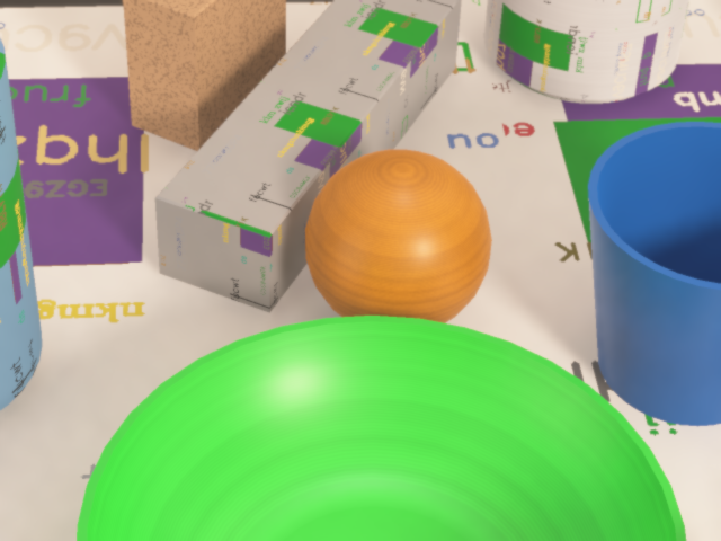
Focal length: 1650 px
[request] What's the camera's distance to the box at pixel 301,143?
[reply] About 624 mm
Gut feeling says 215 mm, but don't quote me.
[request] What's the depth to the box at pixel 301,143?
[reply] About 624 mm
